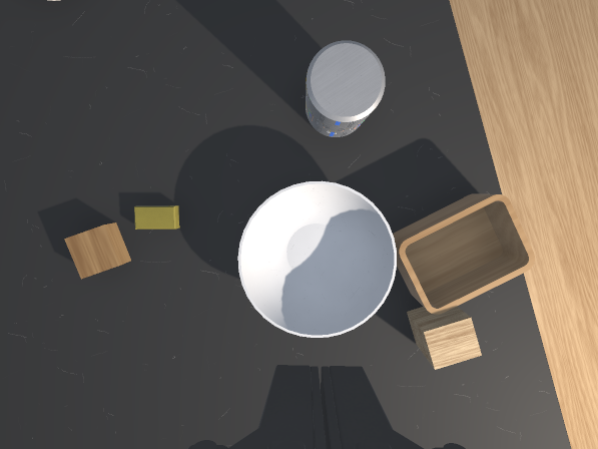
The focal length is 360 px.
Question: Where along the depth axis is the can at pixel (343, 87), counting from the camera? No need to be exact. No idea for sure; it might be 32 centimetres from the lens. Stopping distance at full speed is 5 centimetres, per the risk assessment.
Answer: around 33 centimetres

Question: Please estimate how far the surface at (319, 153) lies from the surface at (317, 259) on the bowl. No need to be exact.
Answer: around 13 centimetres

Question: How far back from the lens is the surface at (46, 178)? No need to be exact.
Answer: around 45 centimetres

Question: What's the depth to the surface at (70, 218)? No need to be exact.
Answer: around 46 centimetres

